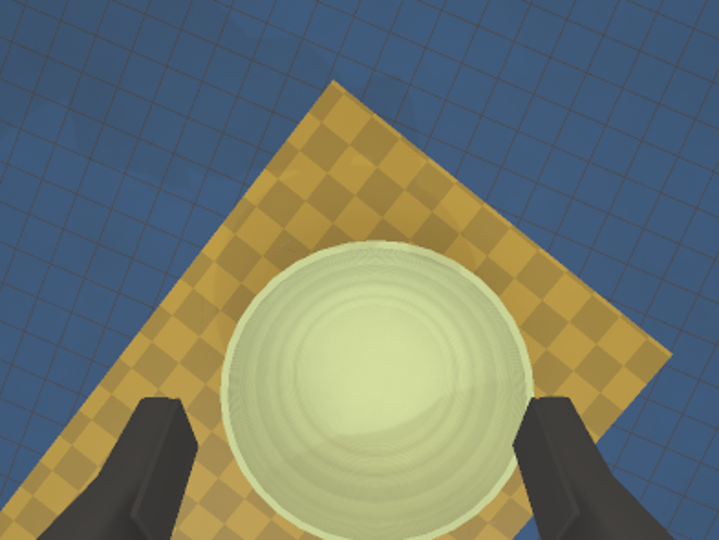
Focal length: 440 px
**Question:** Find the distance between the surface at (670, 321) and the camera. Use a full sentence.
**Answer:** The depth of the surface at (670, 321) is 0.21 metres.

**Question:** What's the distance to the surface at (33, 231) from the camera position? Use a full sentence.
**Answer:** The distance between the lens and the surface at (33, 231) is 0.217 metres.

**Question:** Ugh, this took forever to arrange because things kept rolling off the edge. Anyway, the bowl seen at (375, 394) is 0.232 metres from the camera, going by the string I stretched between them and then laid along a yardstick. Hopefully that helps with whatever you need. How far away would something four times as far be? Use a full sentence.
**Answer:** That would be 0.928 metres.

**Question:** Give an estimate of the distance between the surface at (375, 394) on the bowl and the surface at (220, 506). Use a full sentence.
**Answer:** From the surface at (375, 394) on the bowl to the surface at (220, 506) it is 0.107 metres.

